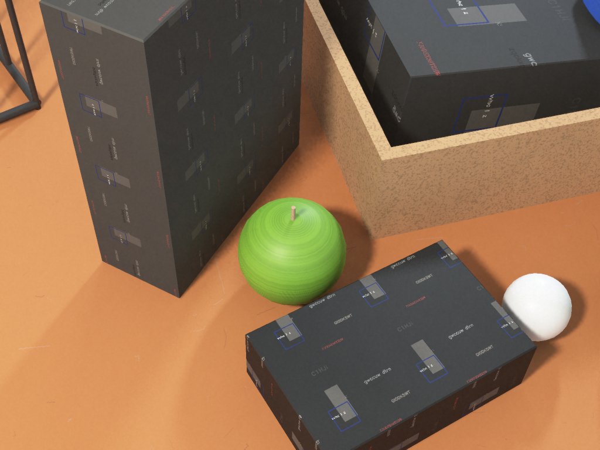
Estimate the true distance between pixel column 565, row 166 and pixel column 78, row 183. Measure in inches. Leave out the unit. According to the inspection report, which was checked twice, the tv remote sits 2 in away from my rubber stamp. 12.8
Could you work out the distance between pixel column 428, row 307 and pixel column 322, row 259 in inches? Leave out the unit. 2.6
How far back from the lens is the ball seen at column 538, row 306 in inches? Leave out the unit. 19.6
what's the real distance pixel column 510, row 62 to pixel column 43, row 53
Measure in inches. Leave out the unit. 14.1
